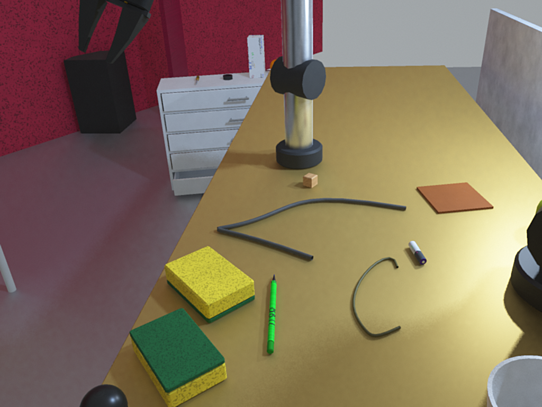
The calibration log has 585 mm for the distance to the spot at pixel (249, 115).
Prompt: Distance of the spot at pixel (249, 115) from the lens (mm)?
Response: 585

